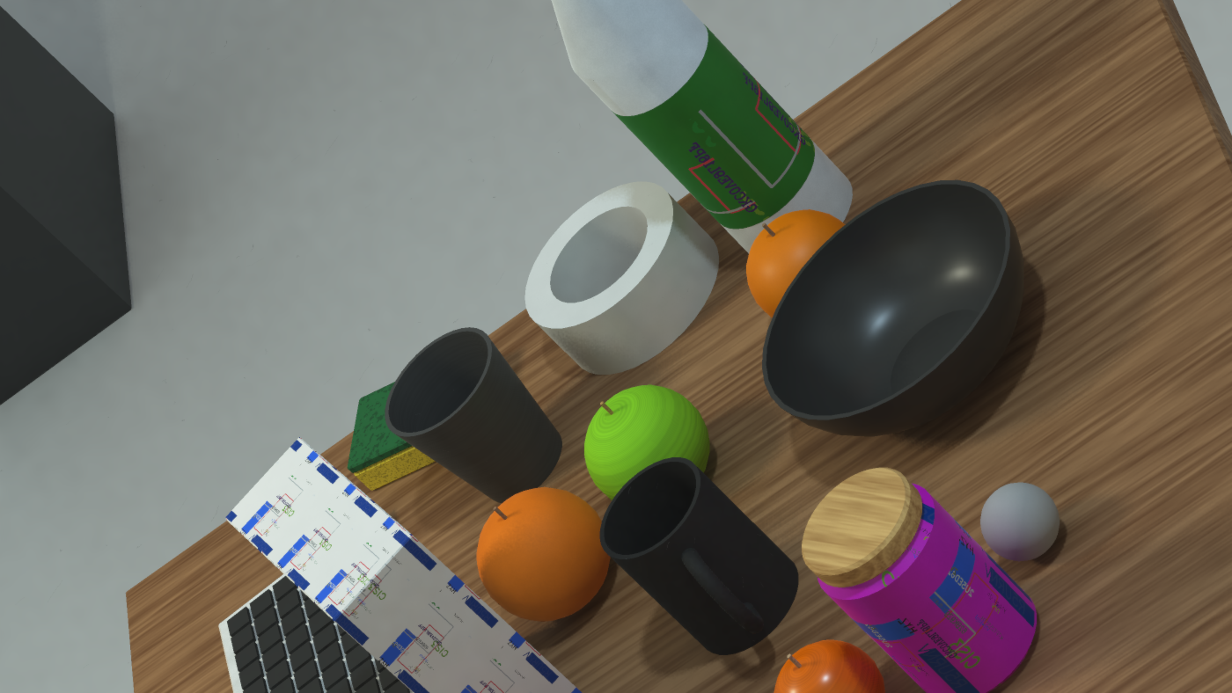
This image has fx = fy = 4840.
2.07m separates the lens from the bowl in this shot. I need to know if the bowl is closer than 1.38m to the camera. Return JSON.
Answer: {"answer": false}
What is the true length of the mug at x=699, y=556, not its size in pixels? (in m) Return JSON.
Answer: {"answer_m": 0.09}
